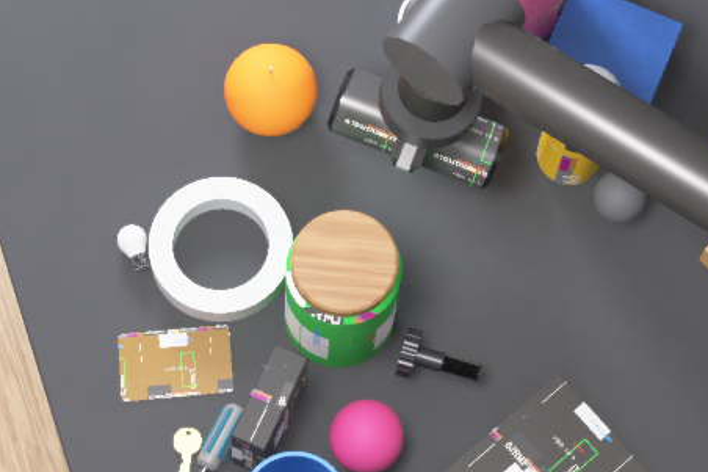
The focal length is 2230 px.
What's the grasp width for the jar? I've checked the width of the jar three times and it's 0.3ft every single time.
0.3ft.

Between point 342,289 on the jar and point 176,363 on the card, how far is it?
Roughly 0.7ft.

